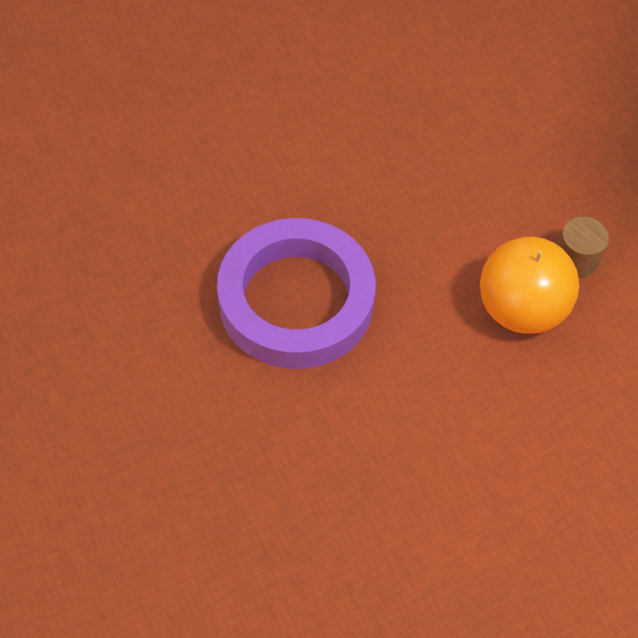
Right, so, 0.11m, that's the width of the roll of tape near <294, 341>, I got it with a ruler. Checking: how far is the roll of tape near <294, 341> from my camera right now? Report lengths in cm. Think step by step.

Real span = 11.0 cm (as stated)
Edge pixels: (217, 293), (374, 293)
Apparent span = 374 - 217 = 157 px
Focal length ≈ 1150 px
Depth = focal length * real span / apparent span = 1150 * 11.0 / 157 = 80.6 cm
